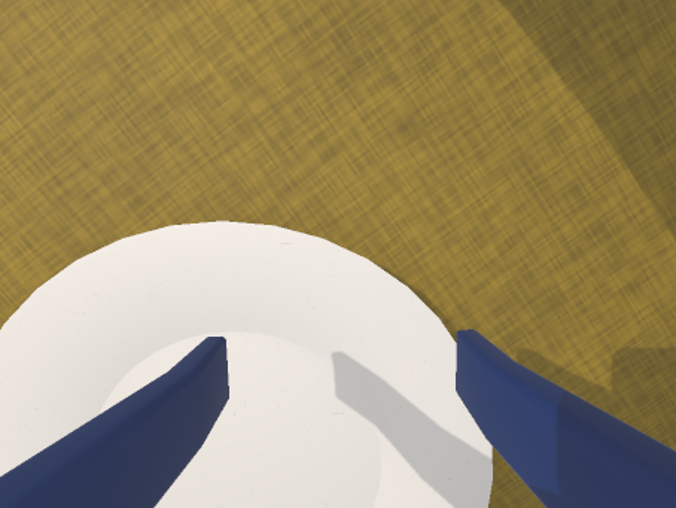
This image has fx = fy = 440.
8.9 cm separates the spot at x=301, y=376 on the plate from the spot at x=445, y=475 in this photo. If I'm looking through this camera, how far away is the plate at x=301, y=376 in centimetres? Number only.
21.7
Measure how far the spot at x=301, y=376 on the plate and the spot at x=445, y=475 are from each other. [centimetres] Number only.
8.9
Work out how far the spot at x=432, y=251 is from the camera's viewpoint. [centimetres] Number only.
21.3
